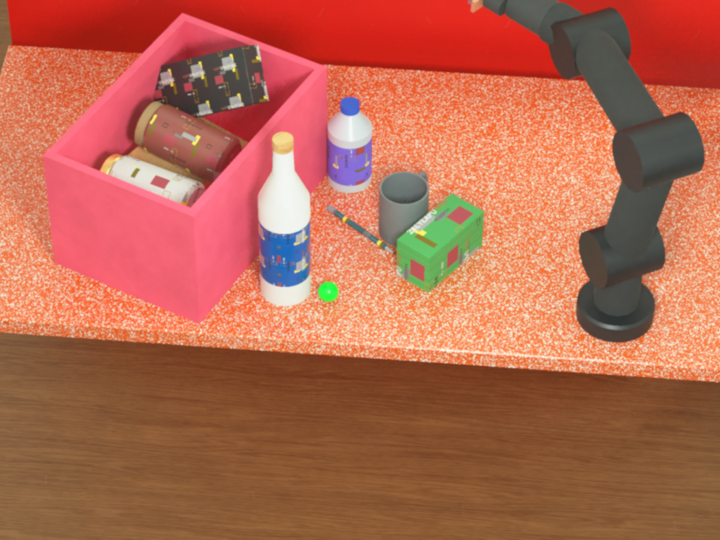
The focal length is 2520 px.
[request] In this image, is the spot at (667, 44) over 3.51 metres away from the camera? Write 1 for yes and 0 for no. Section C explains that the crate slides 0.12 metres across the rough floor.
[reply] 1
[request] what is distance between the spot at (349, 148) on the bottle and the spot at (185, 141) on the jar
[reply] ~0.27 metres
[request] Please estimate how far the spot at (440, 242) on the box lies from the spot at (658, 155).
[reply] ~0.47 metres
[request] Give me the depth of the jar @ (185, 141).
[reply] ~3.77 metres
